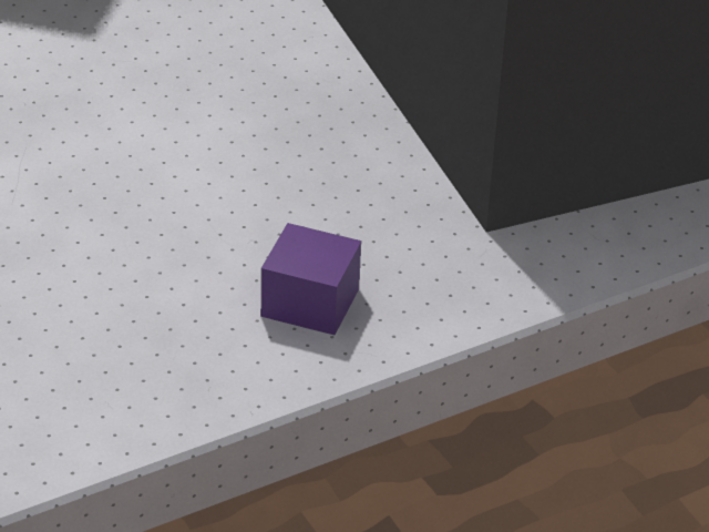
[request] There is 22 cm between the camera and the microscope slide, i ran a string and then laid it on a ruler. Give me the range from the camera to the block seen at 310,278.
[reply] Approx. 74.2 cm.
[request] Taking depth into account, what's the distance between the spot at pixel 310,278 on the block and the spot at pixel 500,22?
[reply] Approx. 10.9 cm.
